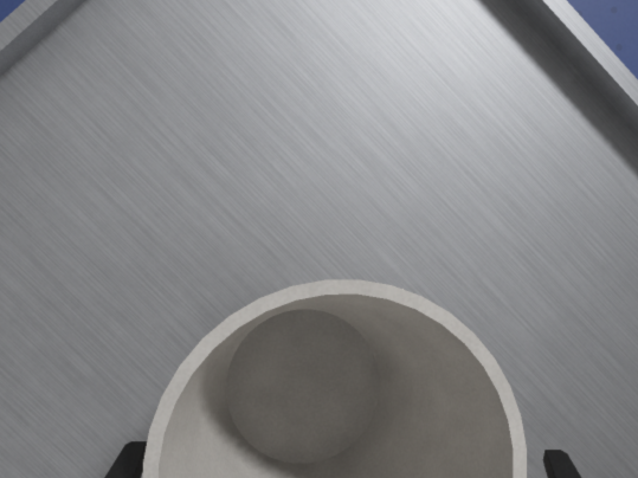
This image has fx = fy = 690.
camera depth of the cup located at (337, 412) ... 0.226 m.
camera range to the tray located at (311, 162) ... 0.229 m.
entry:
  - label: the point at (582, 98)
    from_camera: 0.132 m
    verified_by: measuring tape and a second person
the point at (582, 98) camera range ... 0.132 m.
